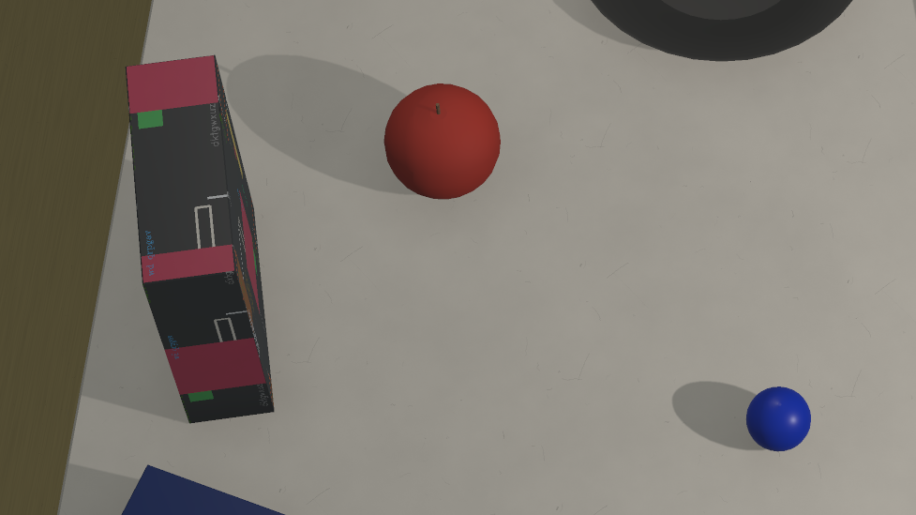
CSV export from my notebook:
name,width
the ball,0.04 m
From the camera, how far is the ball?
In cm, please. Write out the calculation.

Real size = 4.0 cm (your figure)
Opposite edges: (746, 418), (810, 418)
Size in pixels = 810 - 746 = 64 px
Focal length: about 2860 px
Distance from the camera = focal length * real size / size in pixels = 2860 * 4.0 / 64 = 178.8 cm
